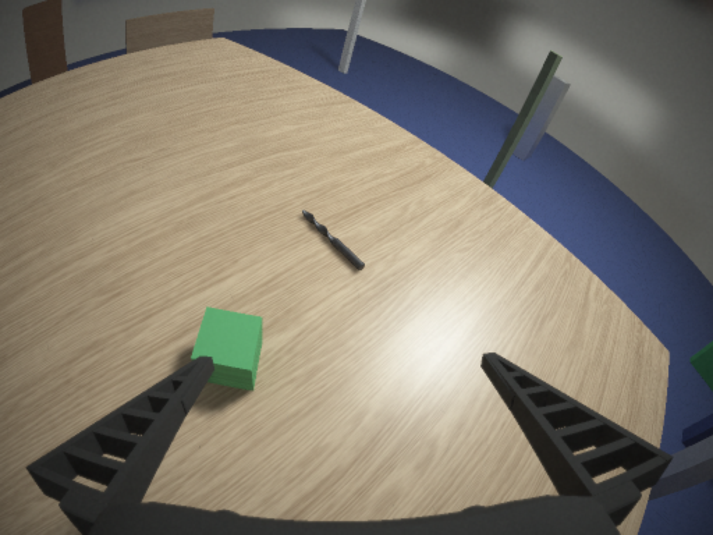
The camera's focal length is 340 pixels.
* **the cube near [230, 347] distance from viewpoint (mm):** 167
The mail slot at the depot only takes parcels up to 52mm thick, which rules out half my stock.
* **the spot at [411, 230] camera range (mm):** 319
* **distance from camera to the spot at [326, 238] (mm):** 284
